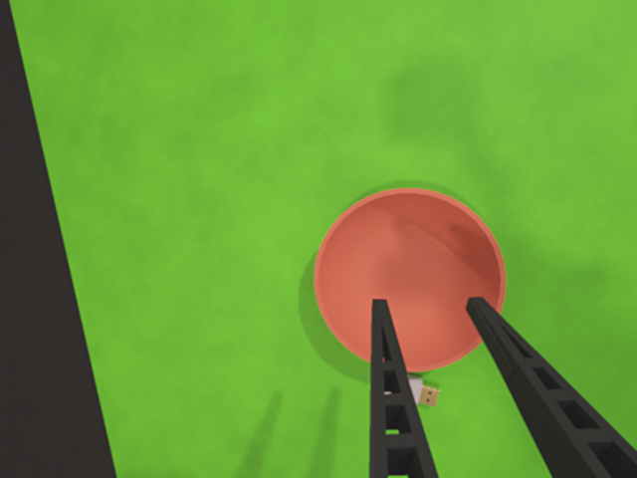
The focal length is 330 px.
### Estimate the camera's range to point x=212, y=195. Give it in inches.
9.9 inches

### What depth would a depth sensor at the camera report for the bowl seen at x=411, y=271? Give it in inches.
8.8 inches

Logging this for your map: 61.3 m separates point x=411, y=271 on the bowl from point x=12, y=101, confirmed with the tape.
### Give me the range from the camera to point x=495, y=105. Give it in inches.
8.3 inches

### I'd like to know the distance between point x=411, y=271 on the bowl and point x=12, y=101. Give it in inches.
Roughly 61.3 inches. The 61.3 m figure must have the wrong number or unit.

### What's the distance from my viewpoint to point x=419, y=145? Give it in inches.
8.7 inches

